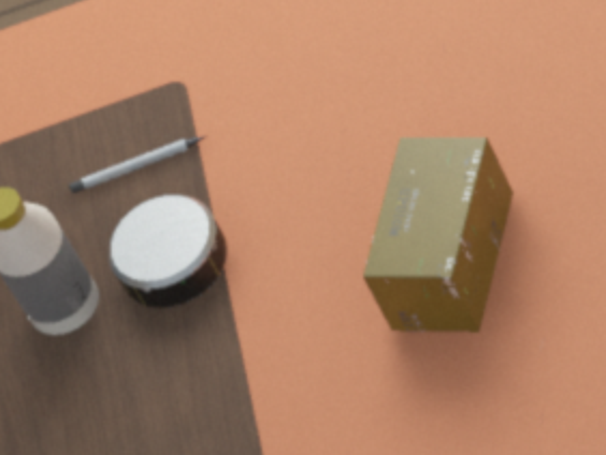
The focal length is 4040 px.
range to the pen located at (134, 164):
3.1 m
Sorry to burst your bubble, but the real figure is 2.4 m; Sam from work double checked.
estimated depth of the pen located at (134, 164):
2.4 m
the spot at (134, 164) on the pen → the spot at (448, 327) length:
0.25 m
